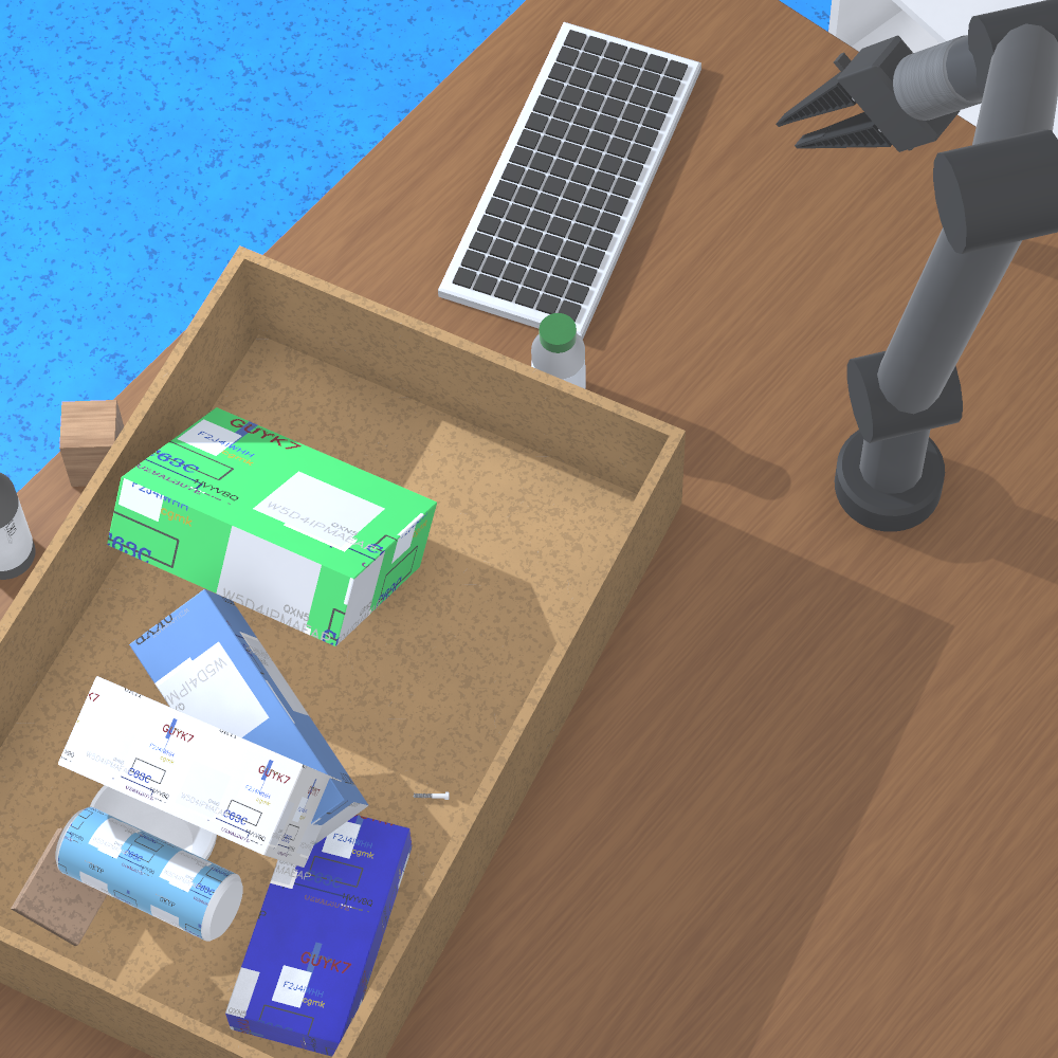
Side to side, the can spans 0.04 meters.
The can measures 0.04 meters across.
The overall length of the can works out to 0.11 meters.
